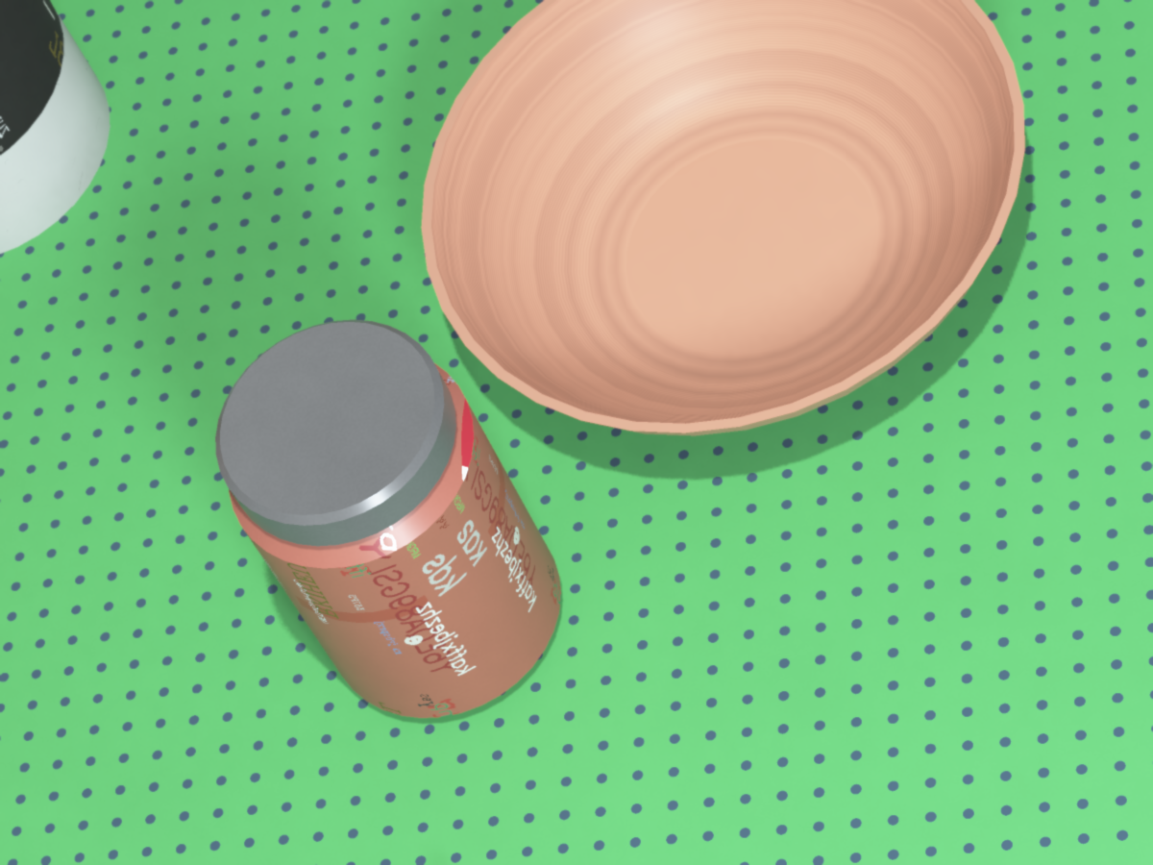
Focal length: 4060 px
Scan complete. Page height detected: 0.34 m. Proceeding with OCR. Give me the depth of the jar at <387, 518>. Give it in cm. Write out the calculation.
Actual span ≈ 6.8 cm
Edge pixels: (277, 580), (498, 458)
Span in the image = √((498 − 277)² + (580 − 458)²) = 252 px
Distance from the camera = focal length × actual span ÷ span in the image = 4060 × 6.8 ÷ 252 = 109.6 cm
